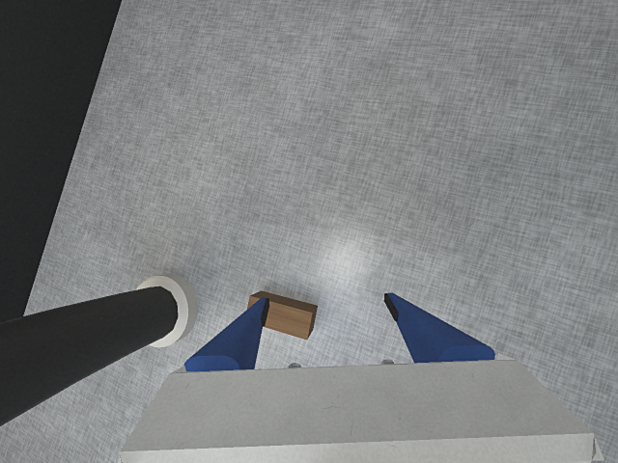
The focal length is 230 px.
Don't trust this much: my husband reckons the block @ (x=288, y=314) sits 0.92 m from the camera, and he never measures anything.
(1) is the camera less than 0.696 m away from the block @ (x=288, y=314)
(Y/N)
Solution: Y
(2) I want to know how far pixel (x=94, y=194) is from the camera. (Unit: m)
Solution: It's about 0.352 m away.
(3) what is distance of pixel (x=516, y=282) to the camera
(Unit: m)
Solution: Estimated at 0.224 m.
